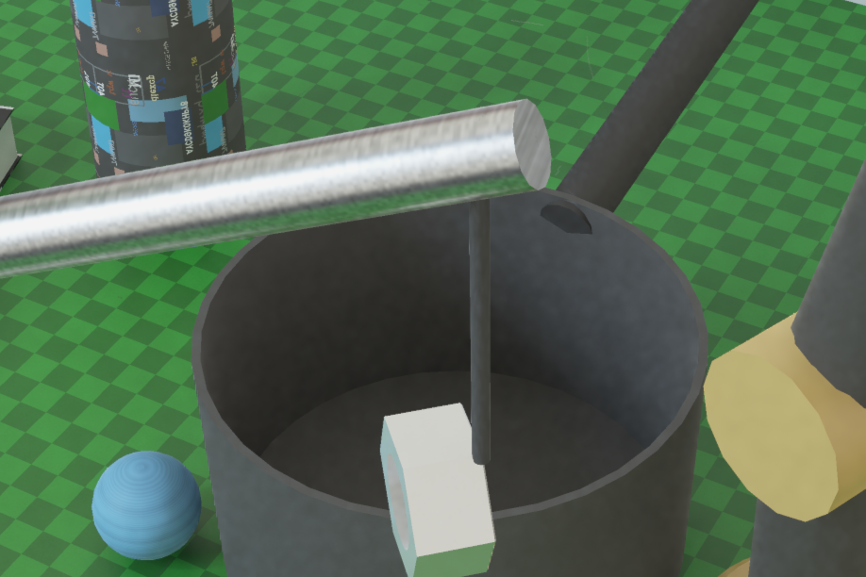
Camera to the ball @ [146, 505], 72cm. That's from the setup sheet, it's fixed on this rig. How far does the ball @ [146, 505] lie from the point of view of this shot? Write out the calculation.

Distance from the camera ≈ 72.0 cm (given)
There's nothing to calculate: the depth is 72.0 cm.
